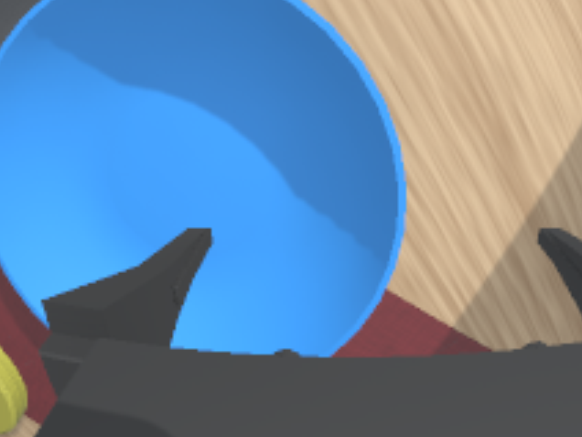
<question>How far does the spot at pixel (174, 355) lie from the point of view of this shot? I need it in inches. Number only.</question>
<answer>2.3</answer>
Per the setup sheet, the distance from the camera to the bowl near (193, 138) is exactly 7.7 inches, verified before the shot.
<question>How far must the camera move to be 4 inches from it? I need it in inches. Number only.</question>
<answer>3.7</answer>
